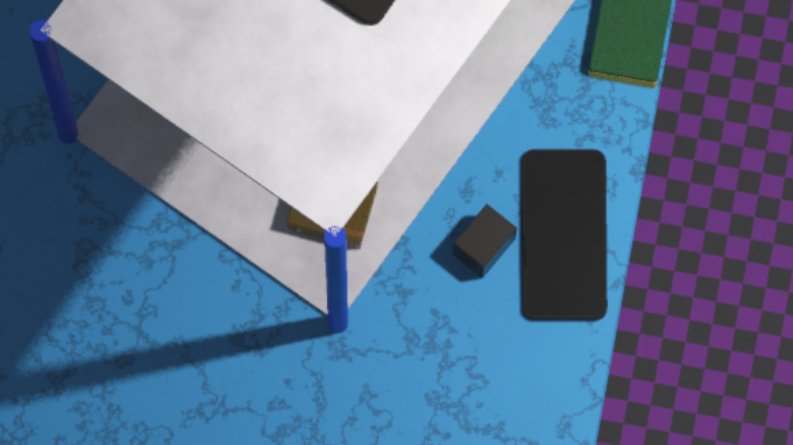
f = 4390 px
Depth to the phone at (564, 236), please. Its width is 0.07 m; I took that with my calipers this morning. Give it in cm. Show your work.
Real size = 7.0 cm (as stated)
Endpoints: (522, 235), (605, 235)
Size in the image = 605 - 522 = 83 px
Distance from the camera = focal length · real size / size in the image = 4390 · 7.0 / 83 = 370.2 cm
